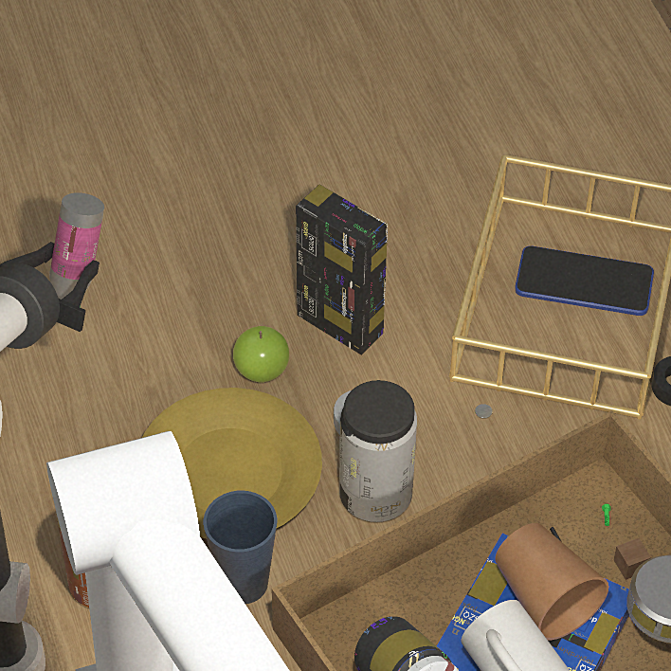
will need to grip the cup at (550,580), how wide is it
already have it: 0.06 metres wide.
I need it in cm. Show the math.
Physical size ≈ 6.0 cm (from the question)
No estimate is needed, so the answer is 6.0 cm.
